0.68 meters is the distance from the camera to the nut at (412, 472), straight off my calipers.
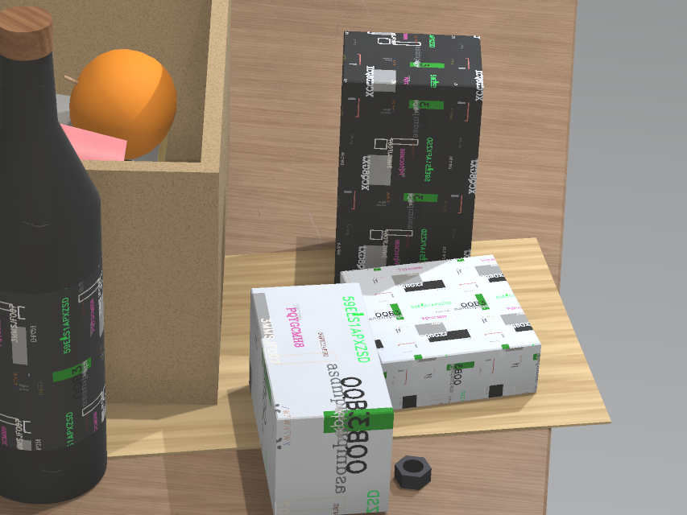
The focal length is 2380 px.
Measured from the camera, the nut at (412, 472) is 0.68 meters away.
